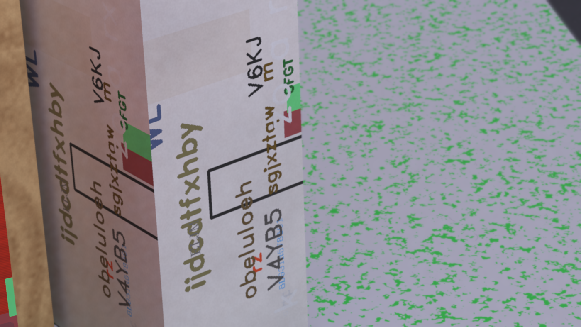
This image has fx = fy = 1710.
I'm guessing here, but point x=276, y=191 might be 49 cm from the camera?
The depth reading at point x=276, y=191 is 63 cm.
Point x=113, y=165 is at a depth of 61 cm.
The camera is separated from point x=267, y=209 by 63 cm.
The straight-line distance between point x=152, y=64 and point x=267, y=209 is 8 cm.
